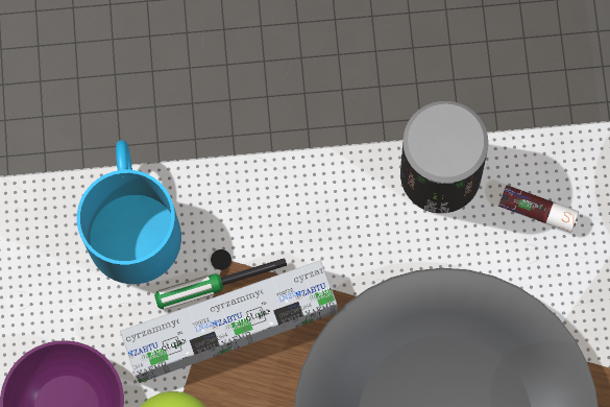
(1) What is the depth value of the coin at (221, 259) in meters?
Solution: Roughly 1.87m from the viewpoint.
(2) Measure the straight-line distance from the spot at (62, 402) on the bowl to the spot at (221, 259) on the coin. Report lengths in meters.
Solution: They're about 0.19m apart.
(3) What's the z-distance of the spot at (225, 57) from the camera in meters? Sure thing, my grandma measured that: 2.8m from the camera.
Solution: 2.8m.
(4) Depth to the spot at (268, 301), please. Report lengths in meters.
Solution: 1.83m from the camera.
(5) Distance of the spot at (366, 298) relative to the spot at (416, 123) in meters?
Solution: It comes to 0.17m.
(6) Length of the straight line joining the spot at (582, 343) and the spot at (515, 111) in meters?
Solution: Straight line: 0.96m.
